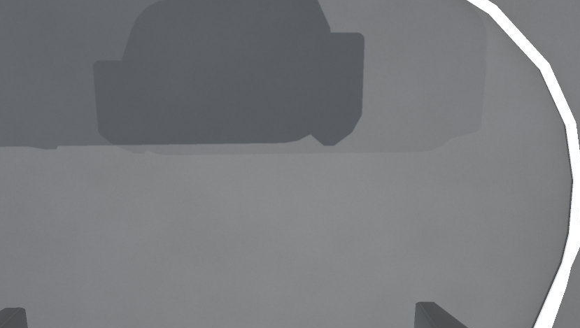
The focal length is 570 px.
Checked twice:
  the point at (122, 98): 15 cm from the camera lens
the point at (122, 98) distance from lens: 15 cm
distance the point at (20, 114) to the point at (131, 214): 4 cm
